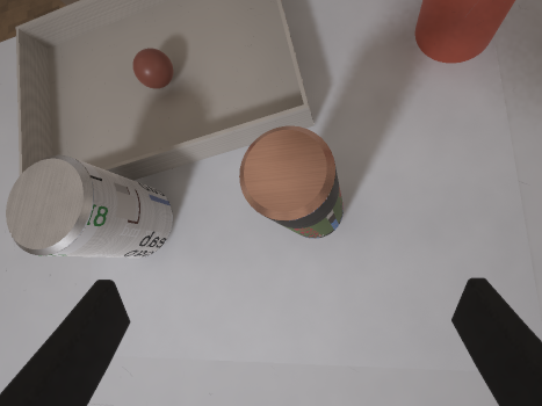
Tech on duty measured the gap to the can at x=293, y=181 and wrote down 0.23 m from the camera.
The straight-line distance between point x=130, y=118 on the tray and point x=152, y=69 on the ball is 0.094 m.
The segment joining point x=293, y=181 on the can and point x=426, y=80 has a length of 0.294 m.
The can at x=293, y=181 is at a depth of 0.23 m.
